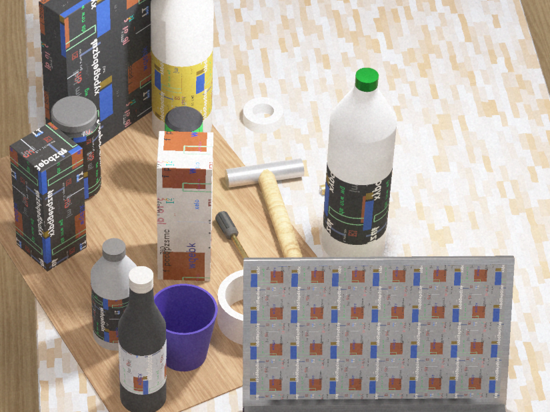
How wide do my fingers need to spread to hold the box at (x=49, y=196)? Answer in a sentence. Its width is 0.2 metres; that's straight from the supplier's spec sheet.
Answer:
You said it's 0.2 metres.
